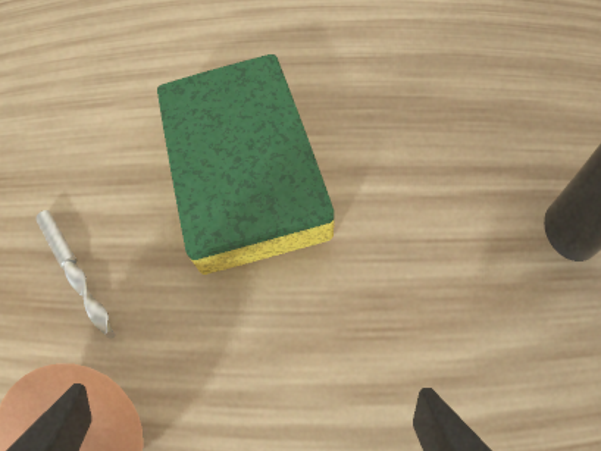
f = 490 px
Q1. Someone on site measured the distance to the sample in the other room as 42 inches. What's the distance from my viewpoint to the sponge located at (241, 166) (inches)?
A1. approx. 8 inches

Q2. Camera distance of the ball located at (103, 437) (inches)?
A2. approx. 5 inches

